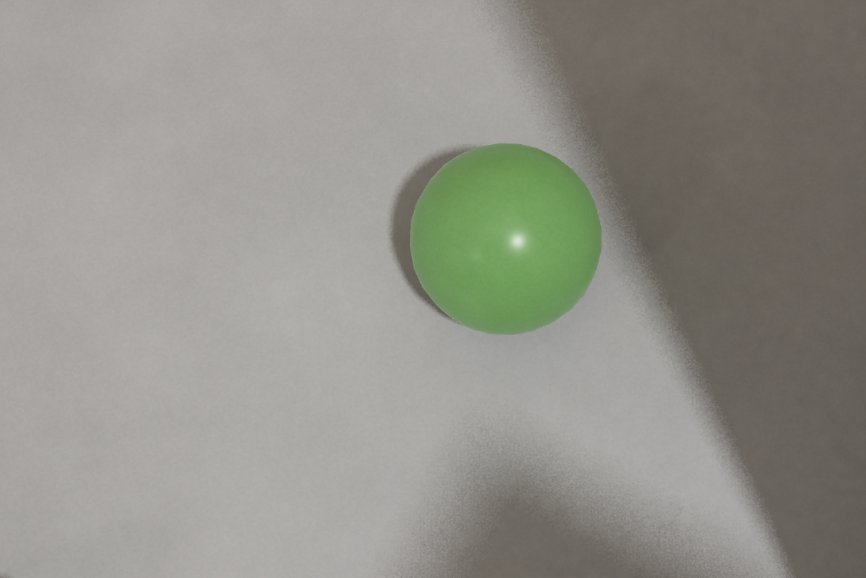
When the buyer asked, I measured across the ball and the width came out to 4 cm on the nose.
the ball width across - 4 cm
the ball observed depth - 25 cm
